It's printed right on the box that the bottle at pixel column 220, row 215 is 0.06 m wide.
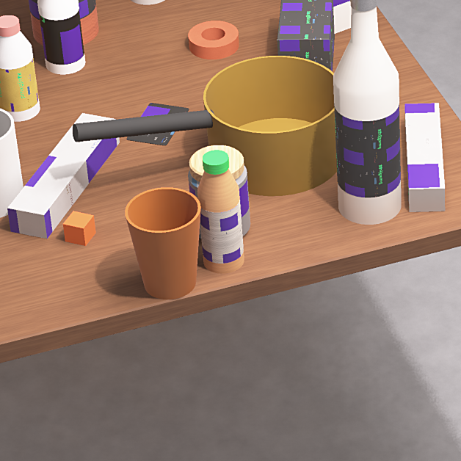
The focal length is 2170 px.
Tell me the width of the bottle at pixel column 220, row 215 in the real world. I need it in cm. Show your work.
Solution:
Actual size = 6.0 cm (given)
No estimate is needed, so the answer is 6.0 cm.
